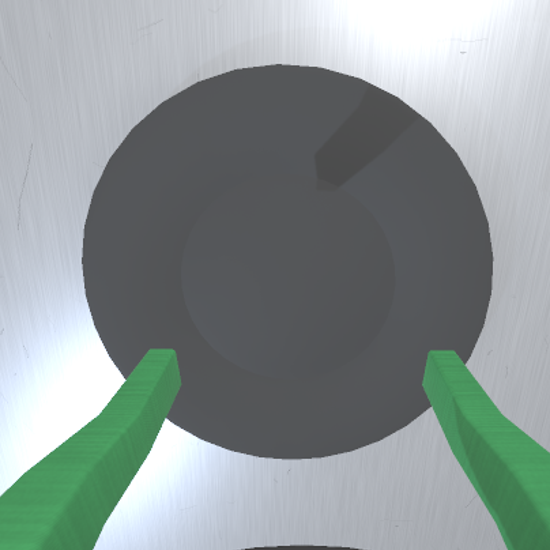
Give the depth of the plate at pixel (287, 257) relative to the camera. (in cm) About 17.7cm.
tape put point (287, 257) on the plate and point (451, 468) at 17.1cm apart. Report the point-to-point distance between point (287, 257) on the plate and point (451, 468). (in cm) 17.1cm.
